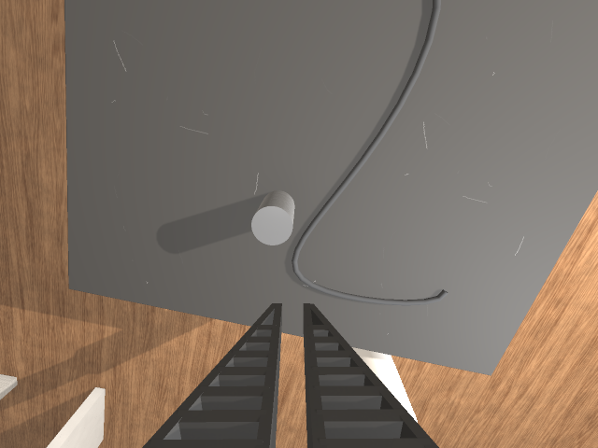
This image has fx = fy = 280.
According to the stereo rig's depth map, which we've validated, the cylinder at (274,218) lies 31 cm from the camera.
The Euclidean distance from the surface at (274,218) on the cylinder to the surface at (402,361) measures 147 cm.
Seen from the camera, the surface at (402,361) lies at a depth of 146 cm.
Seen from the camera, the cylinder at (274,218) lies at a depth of 31 cm.
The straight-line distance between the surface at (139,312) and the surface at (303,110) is 142 cm.
